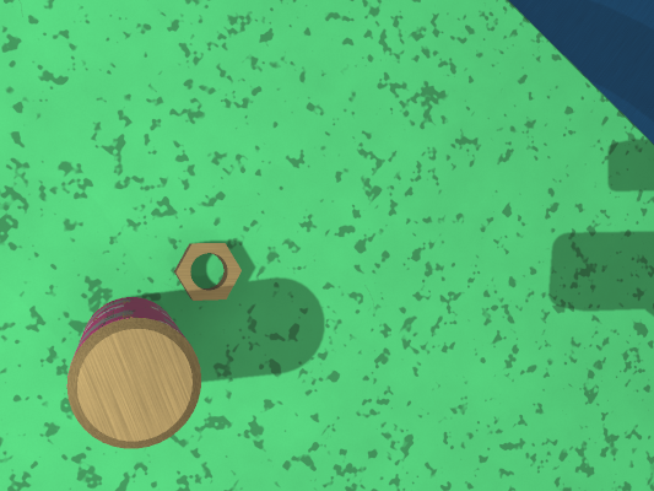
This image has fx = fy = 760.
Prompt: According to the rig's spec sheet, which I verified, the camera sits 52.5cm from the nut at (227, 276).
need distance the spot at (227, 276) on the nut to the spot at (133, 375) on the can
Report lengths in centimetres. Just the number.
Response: 16.3

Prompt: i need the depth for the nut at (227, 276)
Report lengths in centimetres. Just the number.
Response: 52.5

